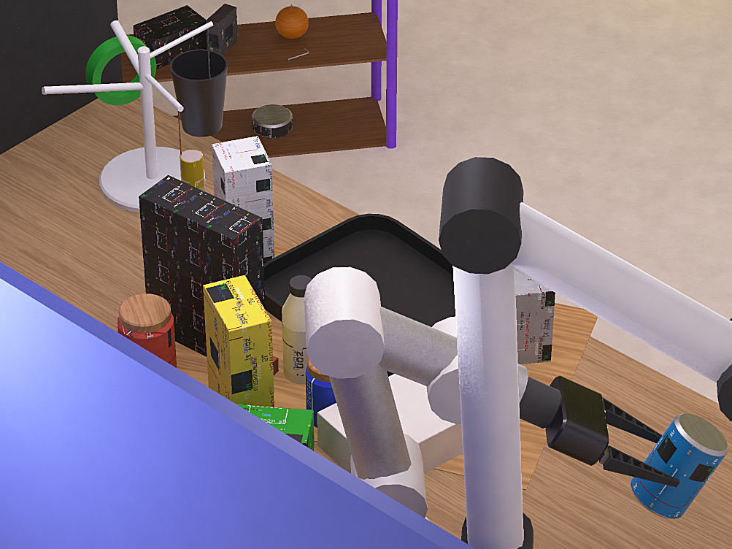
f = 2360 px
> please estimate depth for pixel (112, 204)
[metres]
3.43
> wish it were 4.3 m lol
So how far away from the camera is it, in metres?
3.43
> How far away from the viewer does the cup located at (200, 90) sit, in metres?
3.43
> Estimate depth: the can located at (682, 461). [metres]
2.76
